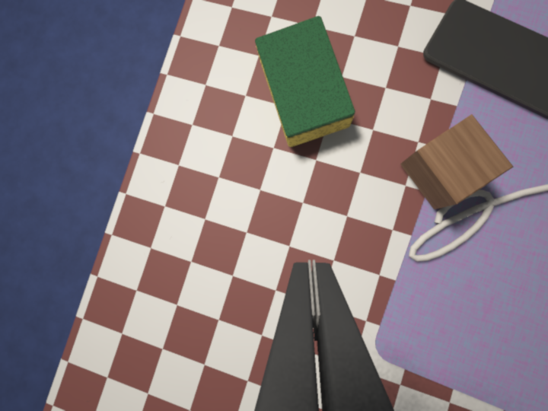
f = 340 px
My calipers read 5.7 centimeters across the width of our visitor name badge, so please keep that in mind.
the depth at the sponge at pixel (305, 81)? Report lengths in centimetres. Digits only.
32

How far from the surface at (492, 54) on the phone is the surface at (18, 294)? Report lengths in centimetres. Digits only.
131.5

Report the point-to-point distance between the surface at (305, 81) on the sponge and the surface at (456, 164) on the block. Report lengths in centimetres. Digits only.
15

